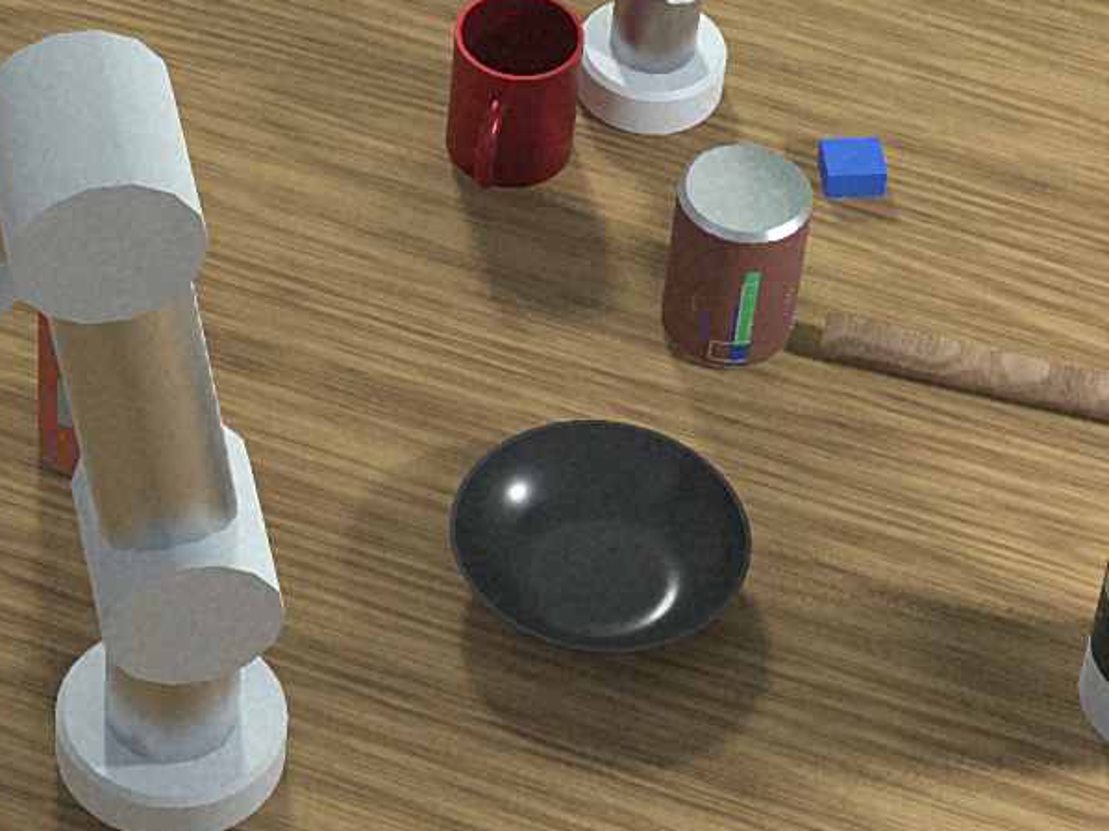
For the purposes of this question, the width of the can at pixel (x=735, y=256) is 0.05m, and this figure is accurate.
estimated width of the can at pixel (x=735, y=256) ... 0.05m
